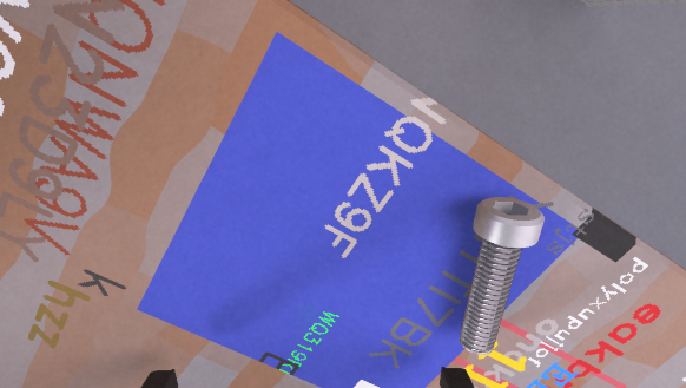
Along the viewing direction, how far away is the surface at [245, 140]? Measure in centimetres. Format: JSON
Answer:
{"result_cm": 11.7}
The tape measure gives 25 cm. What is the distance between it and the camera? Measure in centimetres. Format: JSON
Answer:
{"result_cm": 25}
